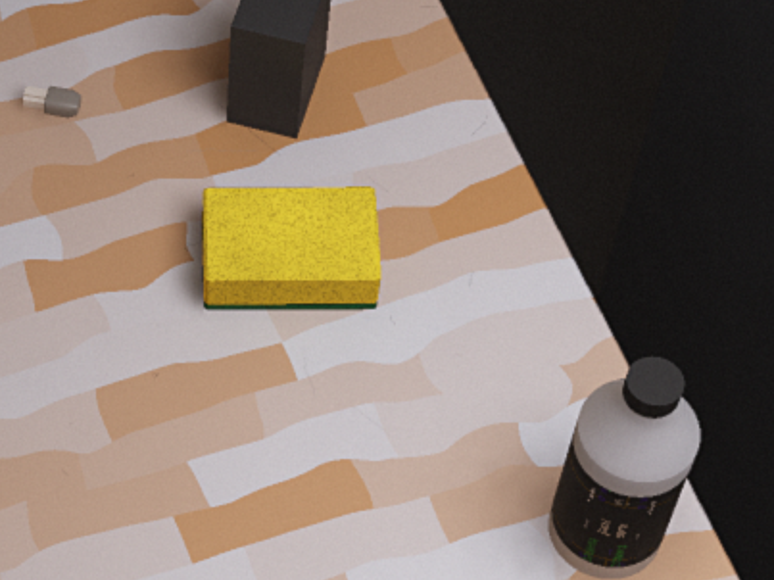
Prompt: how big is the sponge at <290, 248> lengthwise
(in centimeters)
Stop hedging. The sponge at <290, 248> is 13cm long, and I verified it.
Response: Based on your figure, 13 cm.

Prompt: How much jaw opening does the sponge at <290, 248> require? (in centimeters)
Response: 9 cm wide.

